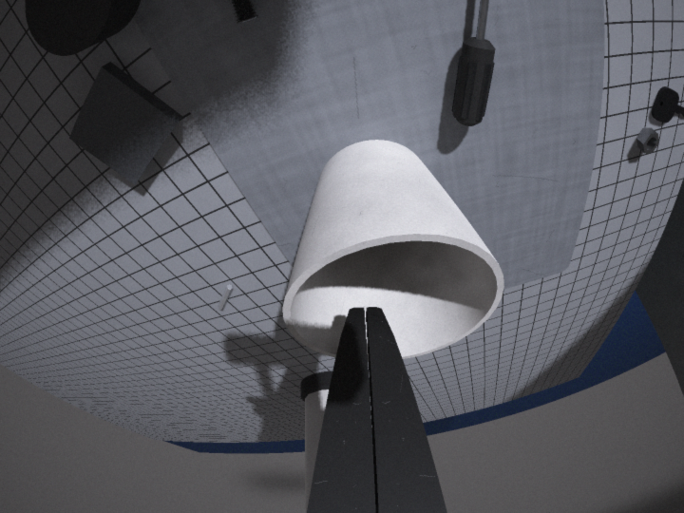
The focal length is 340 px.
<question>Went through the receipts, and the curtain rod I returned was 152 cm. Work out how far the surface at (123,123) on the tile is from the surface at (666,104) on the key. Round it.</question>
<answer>33 cm.</answer>
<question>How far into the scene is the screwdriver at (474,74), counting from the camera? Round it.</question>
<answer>12 cm.</answer>
